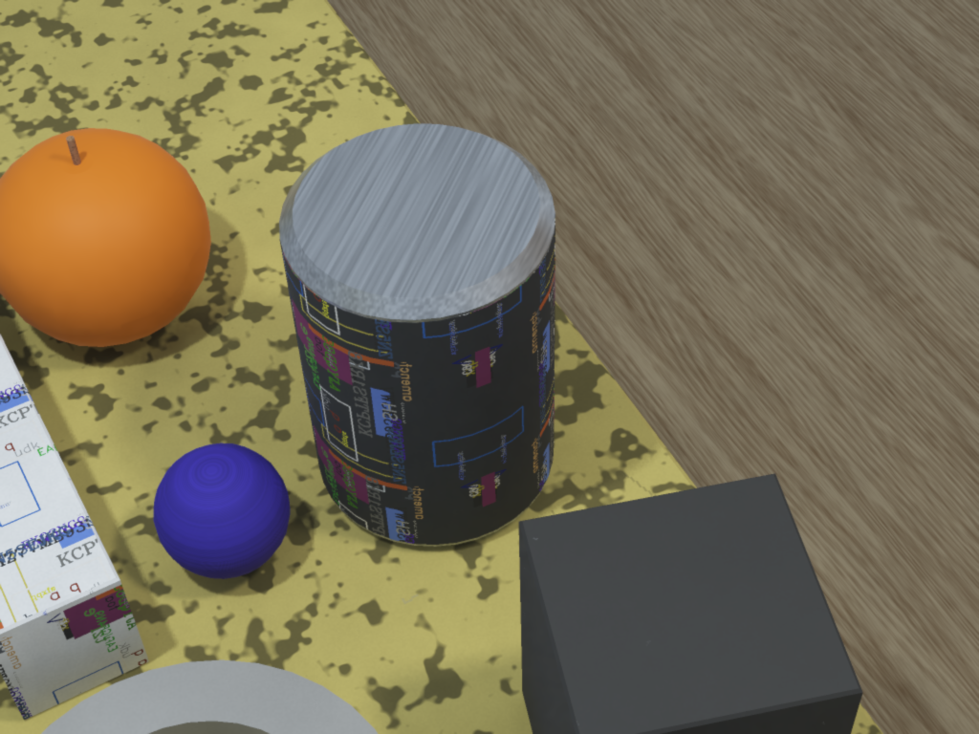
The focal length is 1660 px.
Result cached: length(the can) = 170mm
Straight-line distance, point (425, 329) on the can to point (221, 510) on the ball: 123mm.
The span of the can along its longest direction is 170mm.
